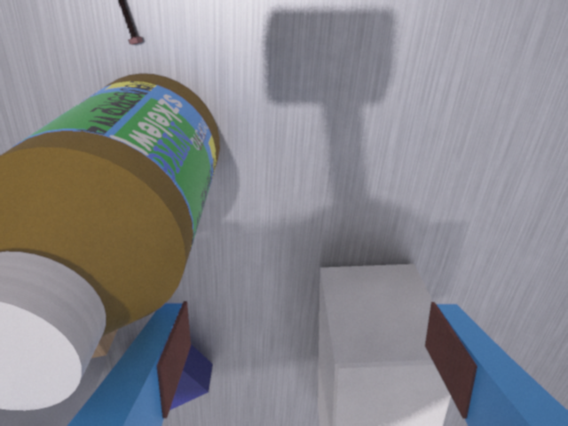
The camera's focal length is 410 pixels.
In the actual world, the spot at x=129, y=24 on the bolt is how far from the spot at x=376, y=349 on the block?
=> 6.1 inches
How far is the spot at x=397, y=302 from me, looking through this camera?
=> 7.3 inches
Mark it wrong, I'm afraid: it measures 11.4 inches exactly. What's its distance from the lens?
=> 11.4 inches
